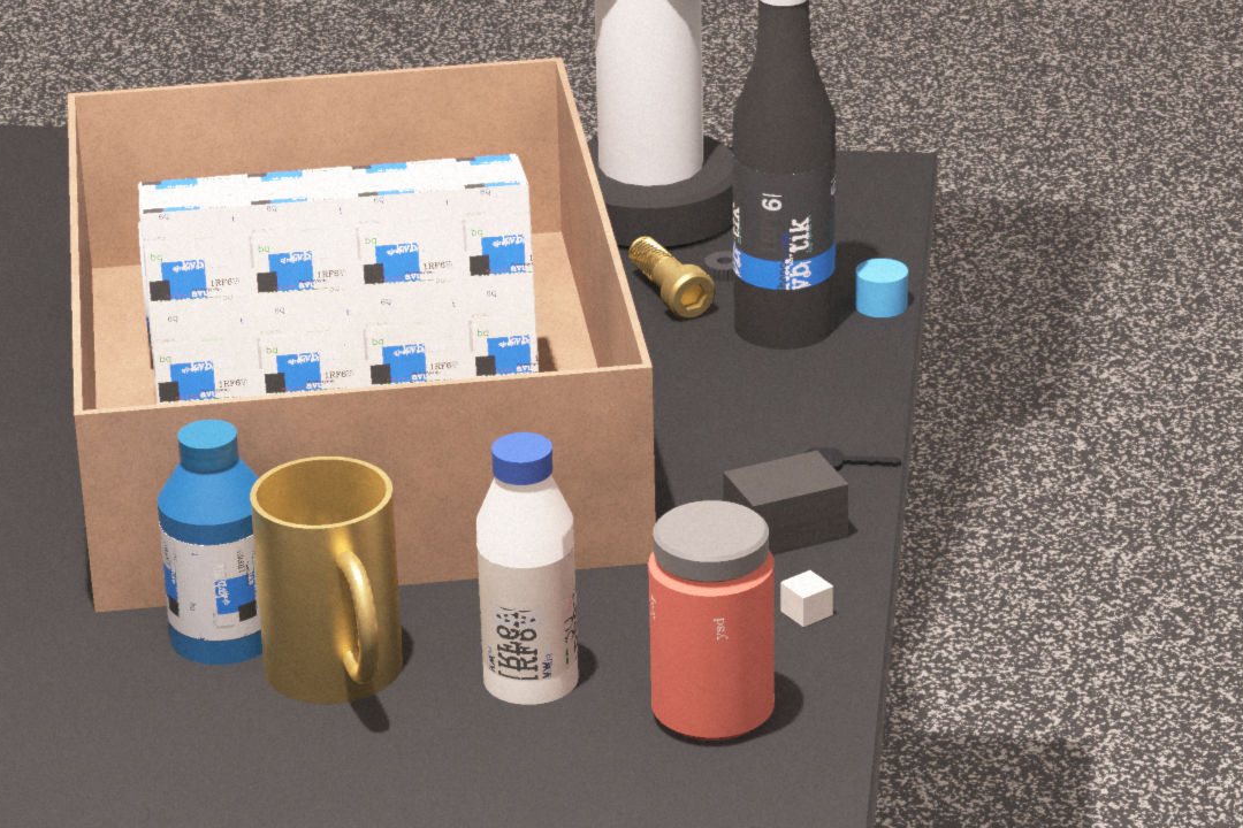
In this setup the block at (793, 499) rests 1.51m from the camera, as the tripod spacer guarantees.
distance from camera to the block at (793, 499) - 1.51m
